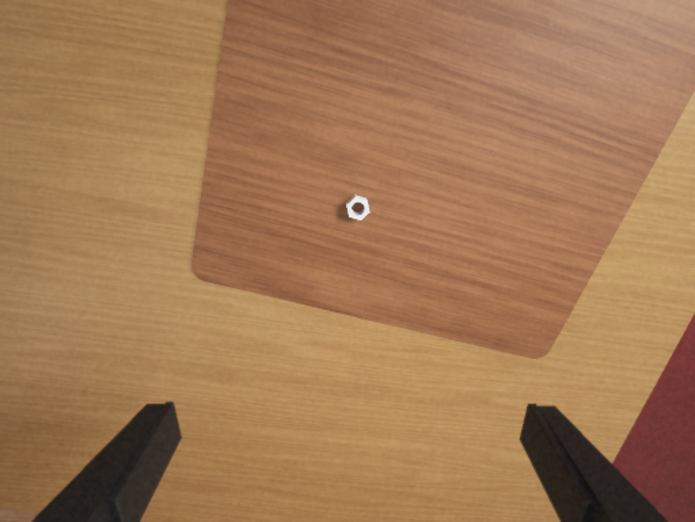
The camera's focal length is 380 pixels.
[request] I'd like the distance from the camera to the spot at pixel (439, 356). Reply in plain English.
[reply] Seen from the camera, the spot at pixel (439, 356) lies at a depth of 35.1cm.
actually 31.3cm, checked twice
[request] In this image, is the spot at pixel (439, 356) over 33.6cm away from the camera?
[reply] No.
